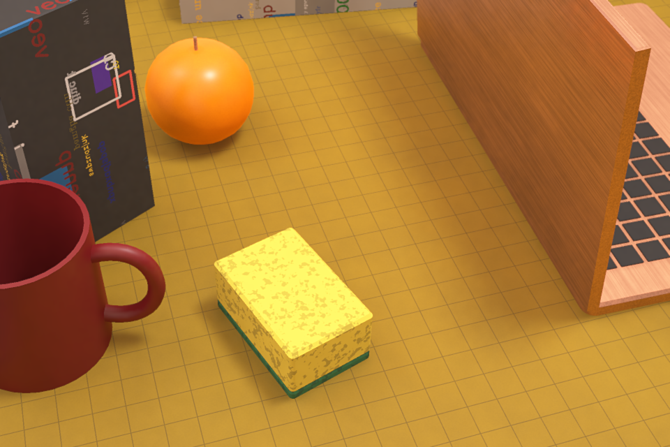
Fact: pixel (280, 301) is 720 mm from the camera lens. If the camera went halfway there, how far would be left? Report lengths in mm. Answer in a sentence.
That comes to 360 mm.

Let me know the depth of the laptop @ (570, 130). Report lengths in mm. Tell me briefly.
718 mm.

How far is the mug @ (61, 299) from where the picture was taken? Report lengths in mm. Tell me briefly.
667 mm from the camera.

